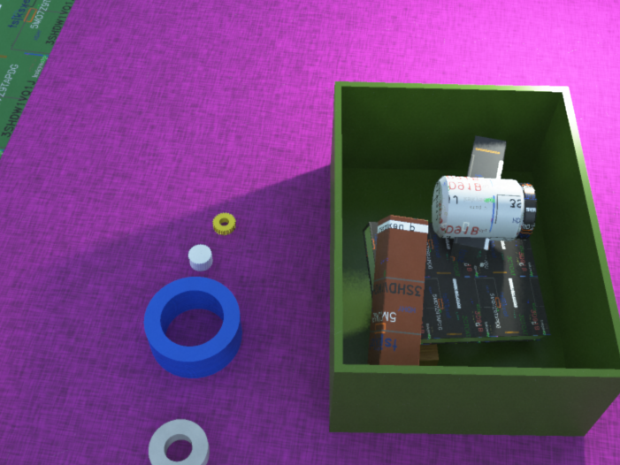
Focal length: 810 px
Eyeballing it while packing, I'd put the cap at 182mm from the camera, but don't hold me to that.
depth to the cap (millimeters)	1056
